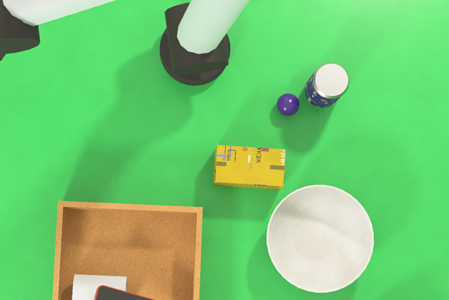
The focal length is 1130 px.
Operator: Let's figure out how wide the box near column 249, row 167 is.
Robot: Width-wise, the box near column 249, row 167 comes in at 0.07 m.
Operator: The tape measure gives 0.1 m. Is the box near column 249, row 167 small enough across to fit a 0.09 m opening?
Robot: No.
